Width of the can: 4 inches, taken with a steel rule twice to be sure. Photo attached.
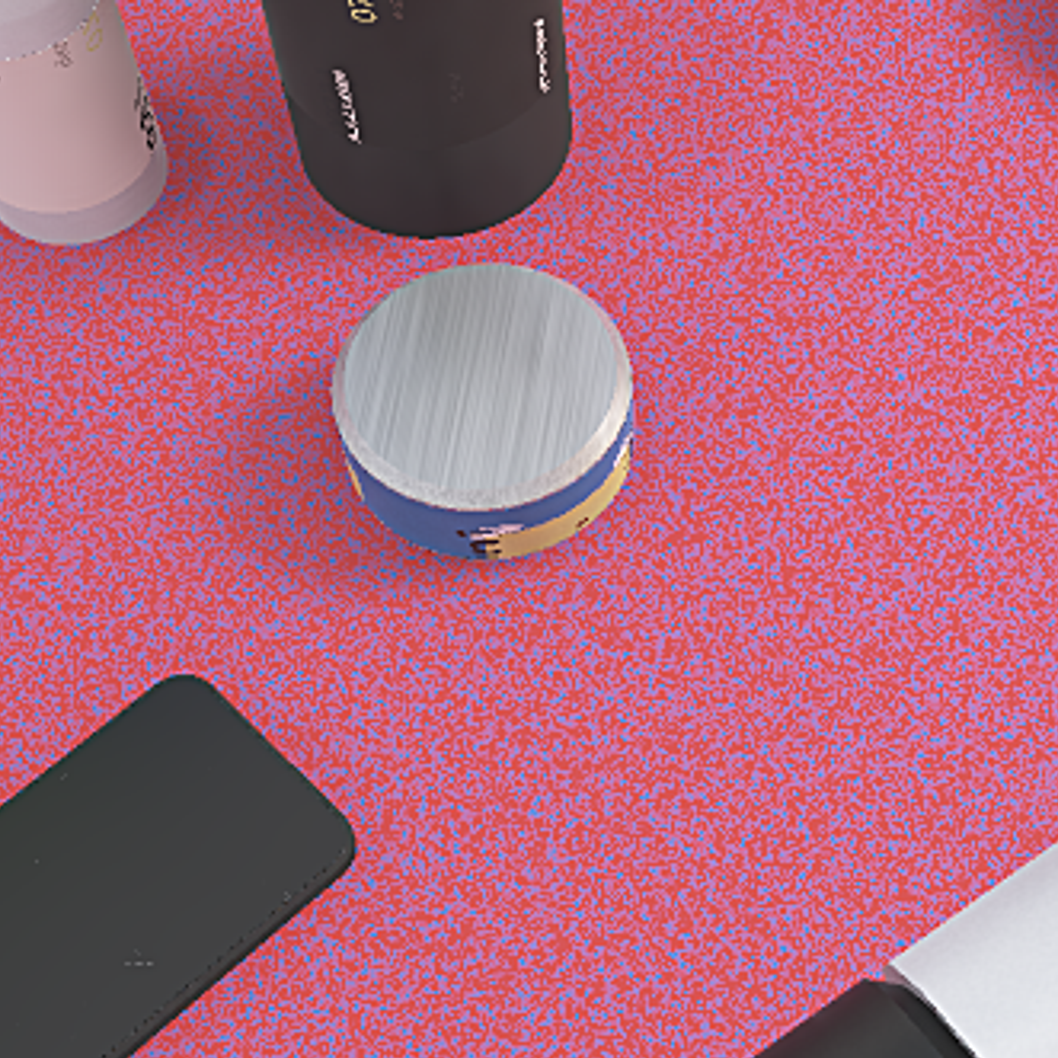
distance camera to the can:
29 inches
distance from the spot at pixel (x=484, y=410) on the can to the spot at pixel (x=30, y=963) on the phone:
9 inches
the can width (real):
4 inches
